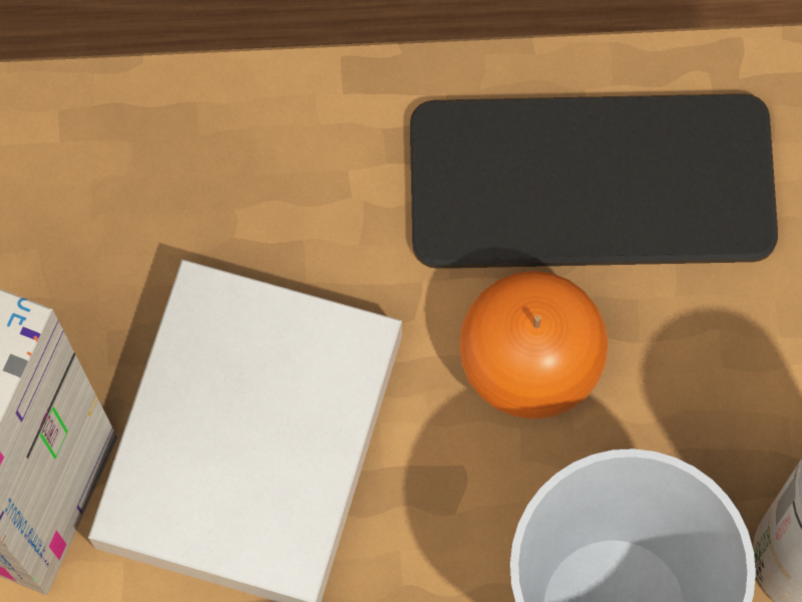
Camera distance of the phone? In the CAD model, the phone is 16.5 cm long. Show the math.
Physical size = 16.5 cm (your figure)
Endpoints: (411, 184), (773, 177)
Apparent size = sqrt((773 - 411)^2 + (184 - 177)^2) = 362 px
Focal length ≈ 2380 px
Depth = focal length * physical size / apparent size = 2380 * 16.5 / 362 = 108.5 cm
